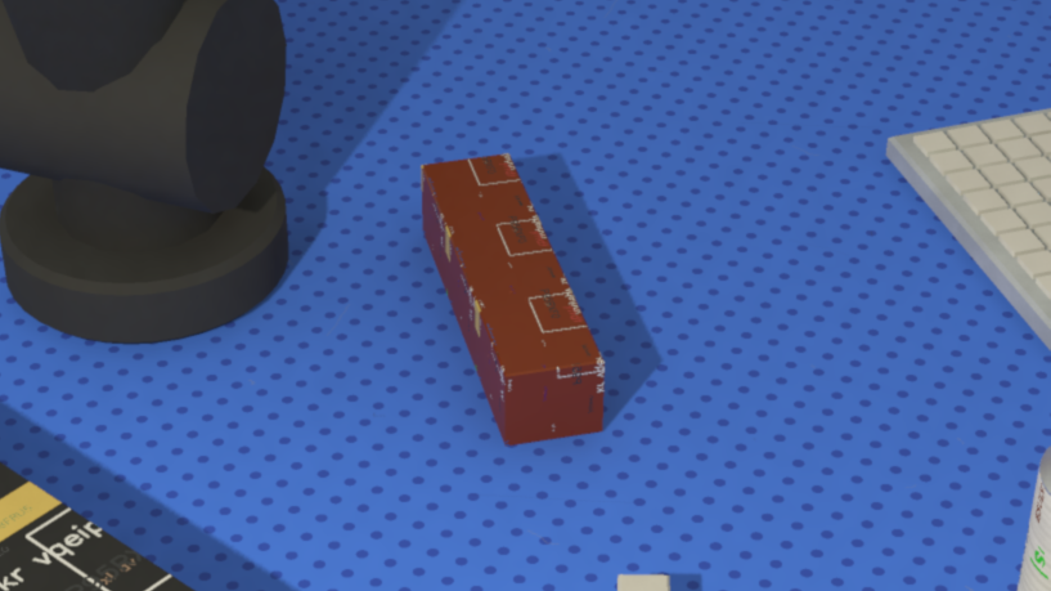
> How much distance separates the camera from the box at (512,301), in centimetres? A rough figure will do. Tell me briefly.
Seen from the camera, the box at (512,301) lies at a depth of 106cm.
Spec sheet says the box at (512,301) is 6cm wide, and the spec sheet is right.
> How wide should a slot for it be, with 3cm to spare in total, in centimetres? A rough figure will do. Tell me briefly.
It works out to 9cm.
